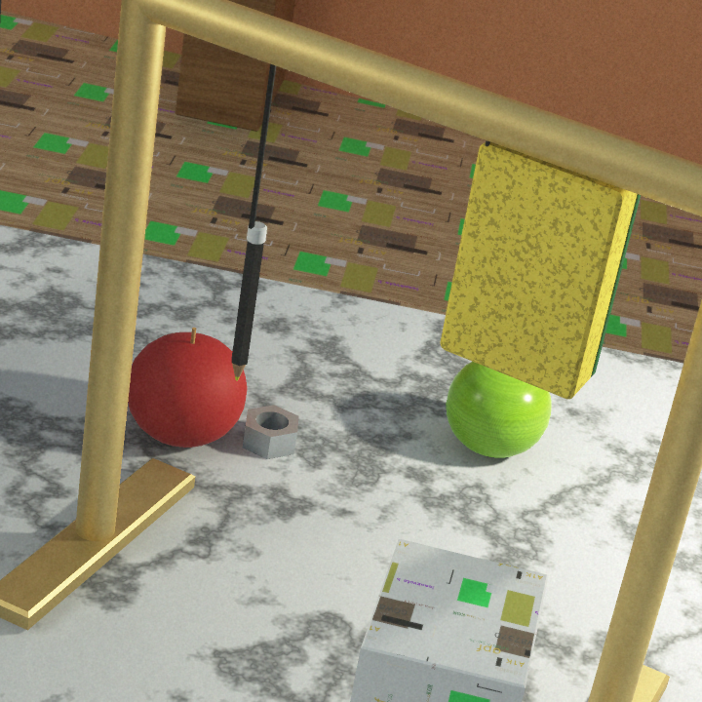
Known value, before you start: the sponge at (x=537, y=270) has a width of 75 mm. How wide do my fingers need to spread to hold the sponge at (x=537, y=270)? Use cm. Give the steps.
Physical size = 7.5 cm, as given
No estimate is needed, so the answer is 7.5 cm.
